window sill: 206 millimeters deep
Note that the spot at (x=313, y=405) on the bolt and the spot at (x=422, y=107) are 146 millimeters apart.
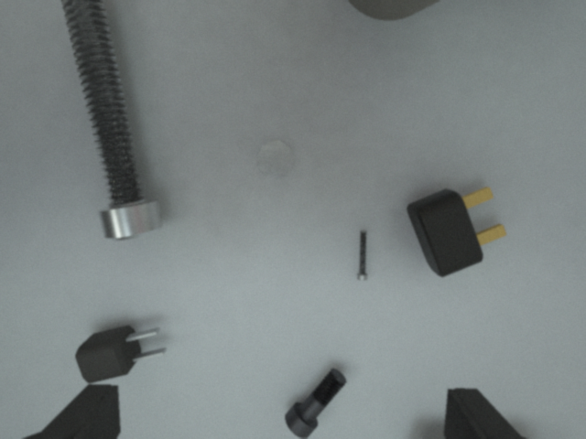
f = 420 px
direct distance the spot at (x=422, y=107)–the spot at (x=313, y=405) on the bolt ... 146 millimeters.
